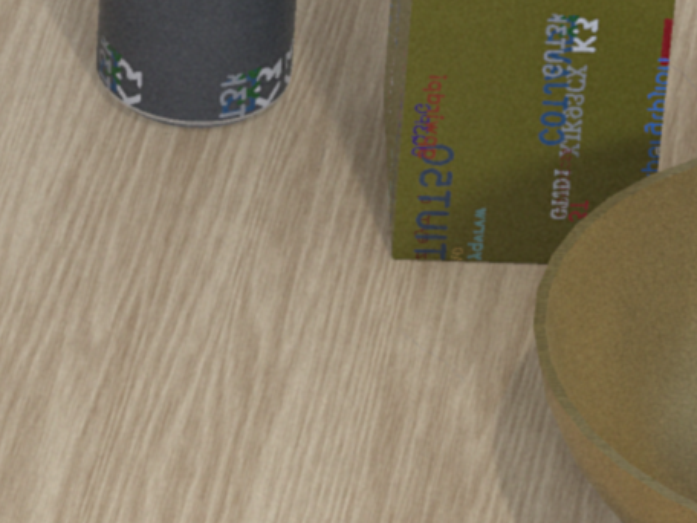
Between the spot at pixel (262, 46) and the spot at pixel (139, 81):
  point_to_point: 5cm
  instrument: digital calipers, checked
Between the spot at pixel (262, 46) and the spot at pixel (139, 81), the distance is 5cm.
